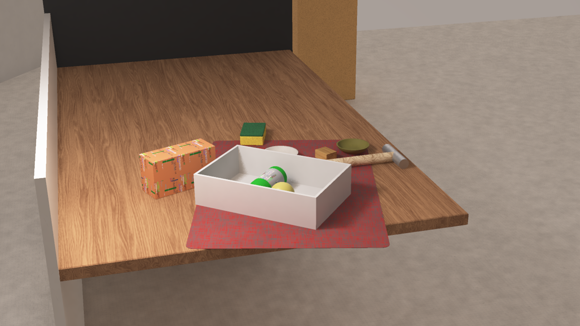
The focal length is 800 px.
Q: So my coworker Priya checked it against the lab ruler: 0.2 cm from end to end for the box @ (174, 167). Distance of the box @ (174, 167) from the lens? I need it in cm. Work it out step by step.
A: 0.2 cm can't be right, so I'll go by the picture.
True size ≈ 18.0 cm
Edges: (141, 178), (215, 159)
Apparent size = √((215 - 141)² + (178 - 159)²) = 76 px
Distance from the camera = focal length × true size / apparent size = 800 × 18.0 / 76 = 189.5 cm
